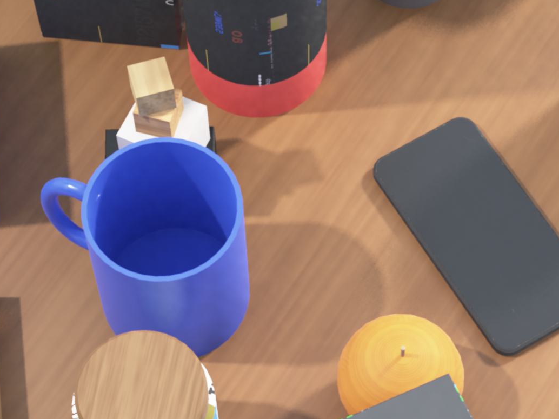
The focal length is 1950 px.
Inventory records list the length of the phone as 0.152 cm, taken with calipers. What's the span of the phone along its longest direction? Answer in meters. About 0.152 meters, going by the photo. Is 0.152 cm a typo?
